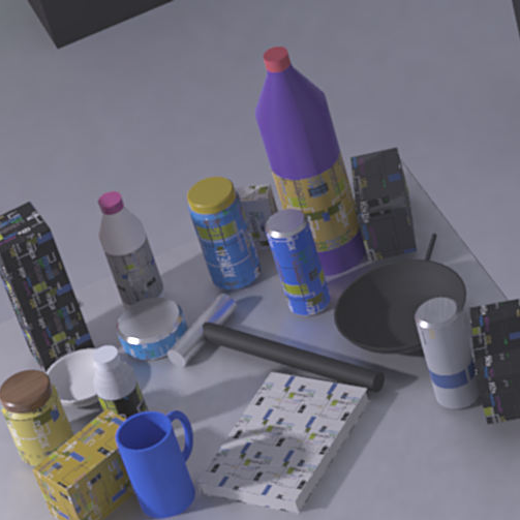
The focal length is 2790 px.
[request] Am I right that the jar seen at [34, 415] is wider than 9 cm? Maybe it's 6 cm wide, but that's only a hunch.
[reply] No
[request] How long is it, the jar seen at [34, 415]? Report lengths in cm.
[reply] 10
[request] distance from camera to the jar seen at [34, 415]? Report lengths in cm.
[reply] 328
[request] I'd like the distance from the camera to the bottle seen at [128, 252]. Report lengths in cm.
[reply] 344
